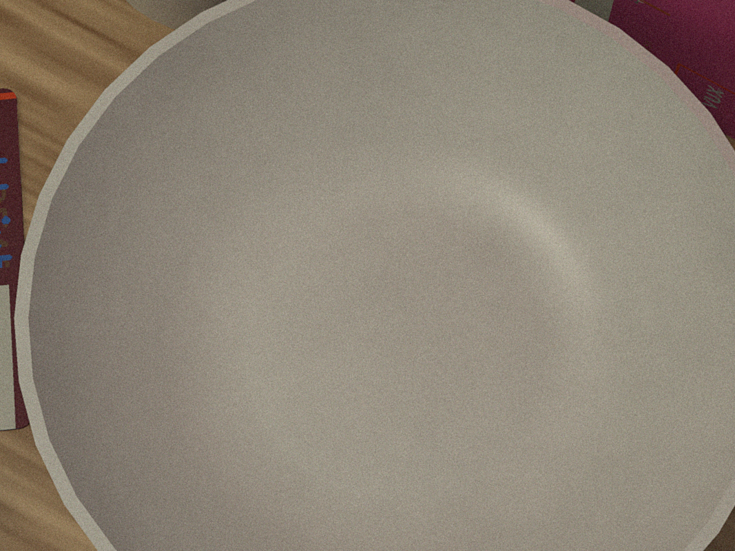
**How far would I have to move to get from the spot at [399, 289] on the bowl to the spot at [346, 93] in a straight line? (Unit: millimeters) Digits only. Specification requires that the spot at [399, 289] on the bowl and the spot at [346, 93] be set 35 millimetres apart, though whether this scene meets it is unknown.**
48

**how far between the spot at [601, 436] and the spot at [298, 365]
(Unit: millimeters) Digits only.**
71

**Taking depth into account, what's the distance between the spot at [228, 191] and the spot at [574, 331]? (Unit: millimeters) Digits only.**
86

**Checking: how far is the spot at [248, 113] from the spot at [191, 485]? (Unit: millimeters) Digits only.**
88

